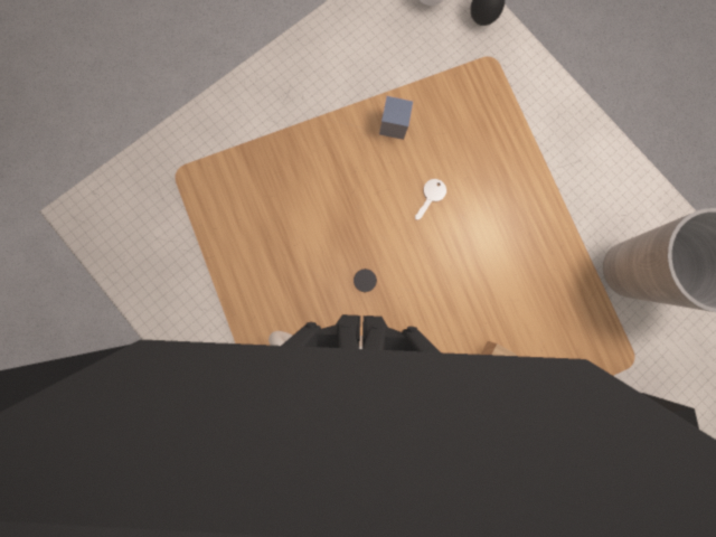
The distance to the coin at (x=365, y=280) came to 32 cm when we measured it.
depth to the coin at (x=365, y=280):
32 cm
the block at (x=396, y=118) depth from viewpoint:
31.2 cm
